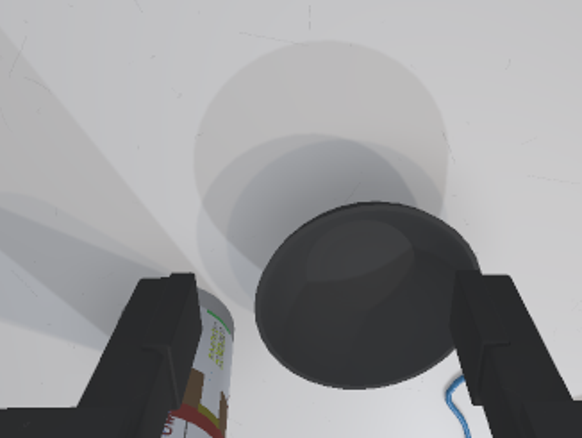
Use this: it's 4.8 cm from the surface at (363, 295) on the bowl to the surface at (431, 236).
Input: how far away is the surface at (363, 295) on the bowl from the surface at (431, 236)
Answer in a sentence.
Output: The answer is 4.8 cm.
